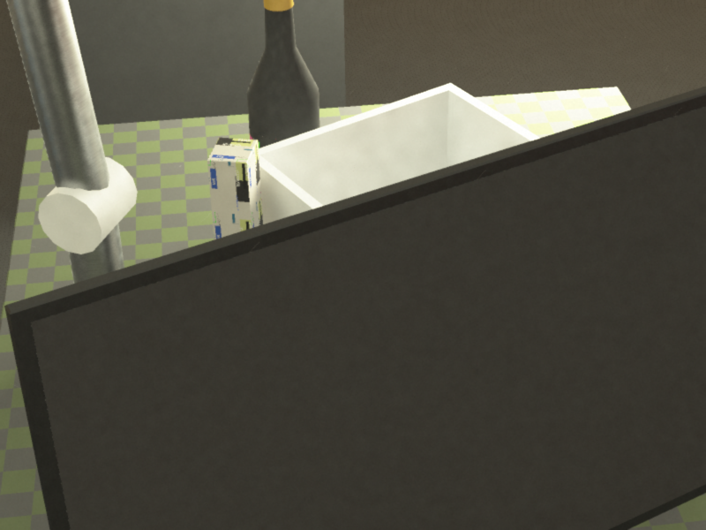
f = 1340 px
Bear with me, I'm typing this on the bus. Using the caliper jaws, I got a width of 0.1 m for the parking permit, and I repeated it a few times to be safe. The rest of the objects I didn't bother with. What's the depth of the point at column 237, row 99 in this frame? Somewhere near 2.452 m.
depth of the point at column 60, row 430 0.678 m or so.
